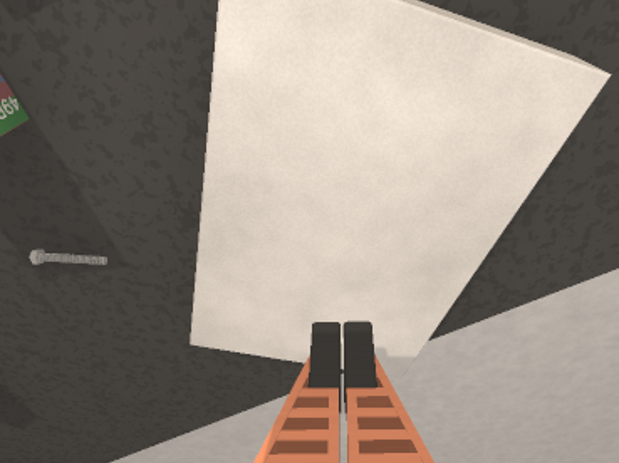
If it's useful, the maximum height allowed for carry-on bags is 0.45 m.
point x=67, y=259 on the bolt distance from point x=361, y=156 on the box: 0.146 m.
